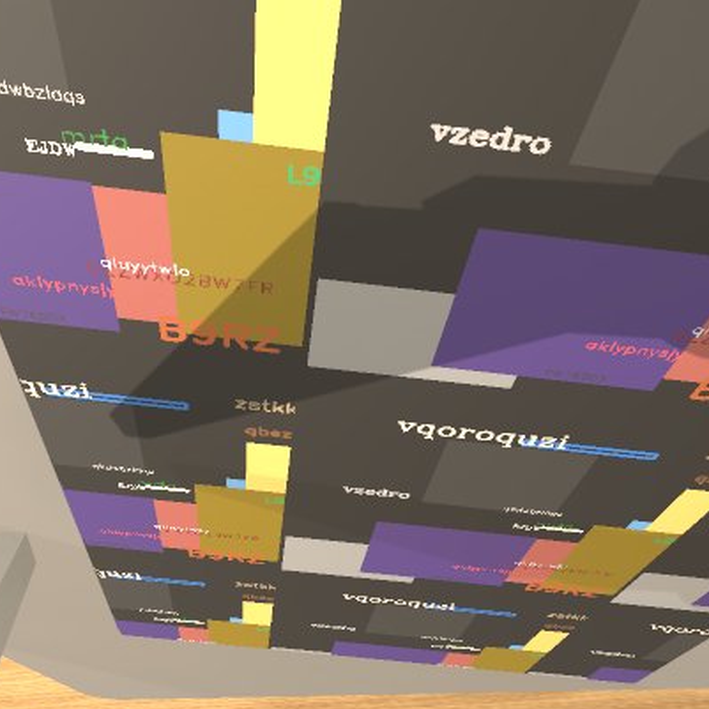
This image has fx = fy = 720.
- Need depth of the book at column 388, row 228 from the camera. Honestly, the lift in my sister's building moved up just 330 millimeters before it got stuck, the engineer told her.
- 67 millimeters
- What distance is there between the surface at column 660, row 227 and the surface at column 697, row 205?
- 3 millimeters
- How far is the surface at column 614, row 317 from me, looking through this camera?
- 76 millimeters
